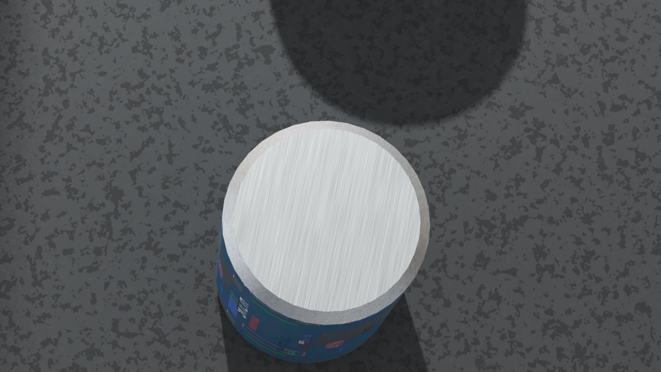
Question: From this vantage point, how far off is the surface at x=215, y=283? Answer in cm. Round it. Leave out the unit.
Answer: 73

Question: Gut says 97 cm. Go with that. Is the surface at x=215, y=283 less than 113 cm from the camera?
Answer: Yes.

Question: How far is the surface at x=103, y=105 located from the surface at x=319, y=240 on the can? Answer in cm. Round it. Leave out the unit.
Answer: 16

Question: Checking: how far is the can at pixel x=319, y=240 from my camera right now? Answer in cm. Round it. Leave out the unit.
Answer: 63

